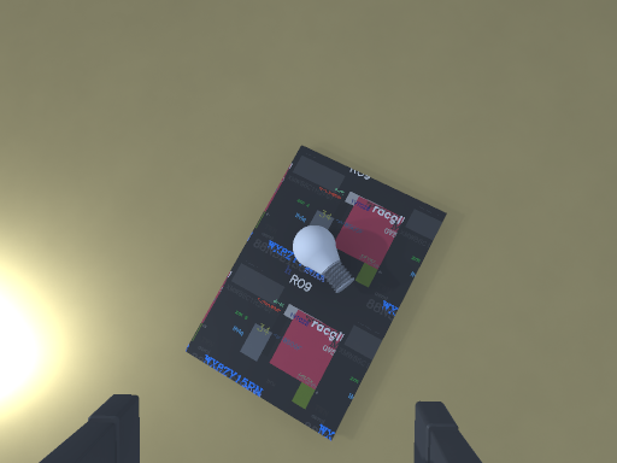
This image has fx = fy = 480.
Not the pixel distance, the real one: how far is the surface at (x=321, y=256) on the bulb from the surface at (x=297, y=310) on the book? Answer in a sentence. Measured in 3D, the distance from the surface at (x=321, y=256) on the bulb to the surface at (x=297, y=310) on the book is 4.9cm.
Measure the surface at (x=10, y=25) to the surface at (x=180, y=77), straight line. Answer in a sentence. The segment joining the surface at (x=10, y=25) and the surface at (x=180, y=77) has a length of 18.5cm.
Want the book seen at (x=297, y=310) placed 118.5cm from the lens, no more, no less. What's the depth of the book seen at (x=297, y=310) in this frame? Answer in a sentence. Seen from the camera, the book seen at (x=297, y=310) lies at a depth of 35cm.
